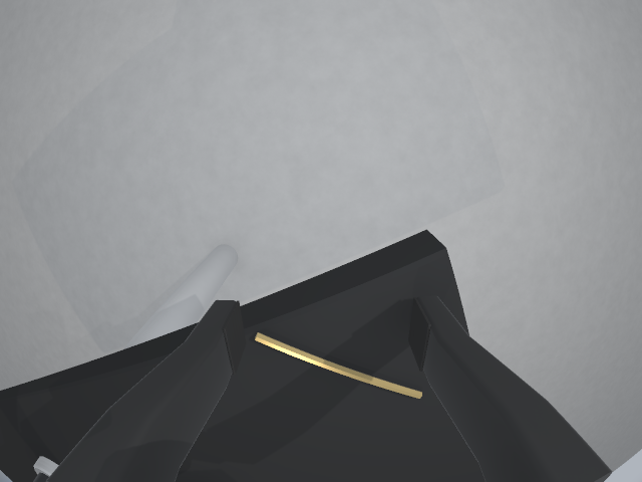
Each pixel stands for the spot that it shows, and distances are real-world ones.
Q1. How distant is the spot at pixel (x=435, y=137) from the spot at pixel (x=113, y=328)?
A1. 148.5 cm

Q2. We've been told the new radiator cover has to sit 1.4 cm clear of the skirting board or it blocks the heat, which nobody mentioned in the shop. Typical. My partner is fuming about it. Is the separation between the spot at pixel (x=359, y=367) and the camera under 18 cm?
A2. Yes

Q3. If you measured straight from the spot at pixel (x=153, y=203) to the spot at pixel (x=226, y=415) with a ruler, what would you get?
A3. 99 cm

